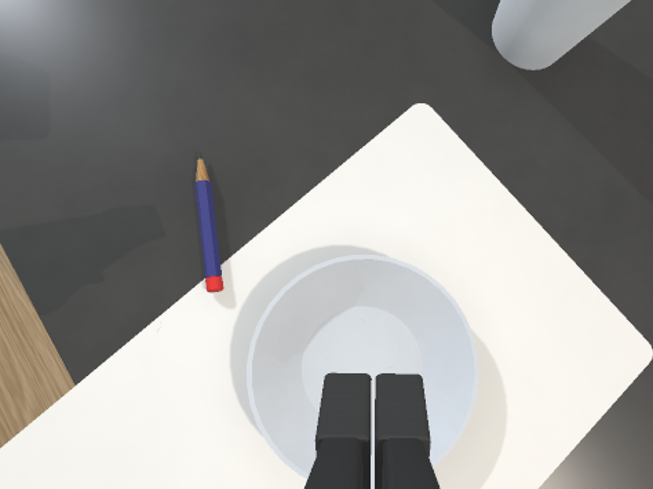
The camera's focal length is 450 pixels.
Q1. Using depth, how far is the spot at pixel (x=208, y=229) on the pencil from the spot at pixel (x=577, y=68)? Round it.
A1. Approximately 31 cm.

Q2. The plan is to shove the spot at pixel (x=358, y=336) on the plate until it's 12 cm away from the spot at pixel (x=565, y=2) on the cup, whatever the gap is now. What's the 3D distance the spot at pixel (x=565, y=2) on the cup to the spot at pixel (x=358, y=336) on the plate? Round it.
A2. Around 24 cm, point to point.

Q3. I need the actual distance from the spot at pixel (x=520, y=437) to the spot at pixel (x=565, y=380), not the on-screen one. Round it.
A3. I'd say 5 cm.

